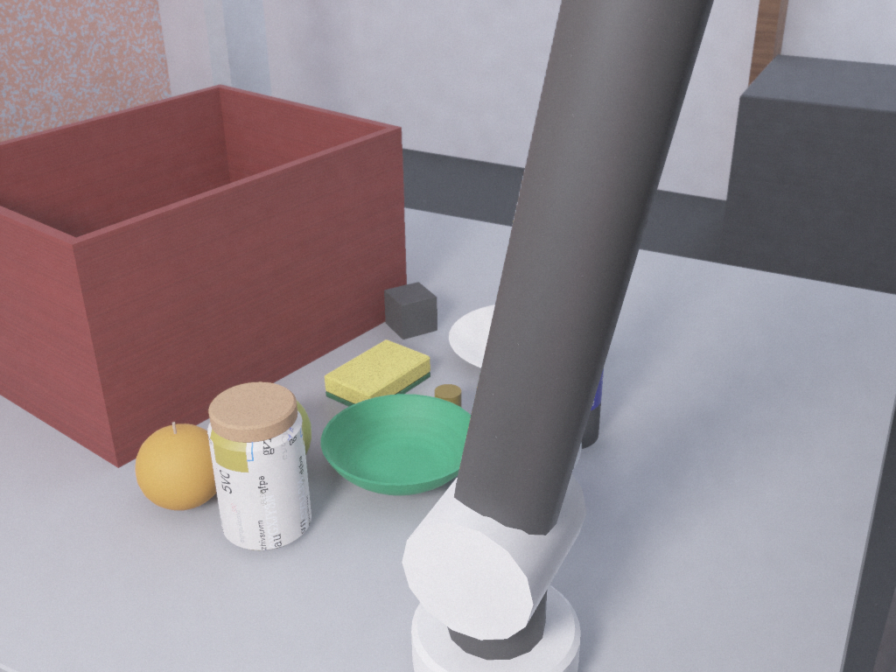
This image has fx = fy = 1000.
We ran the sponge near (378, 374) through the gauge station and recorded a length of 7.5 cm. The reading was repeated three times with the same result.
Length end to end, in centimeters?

7.5 cm

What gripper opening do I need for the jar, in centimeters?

5.3 cm

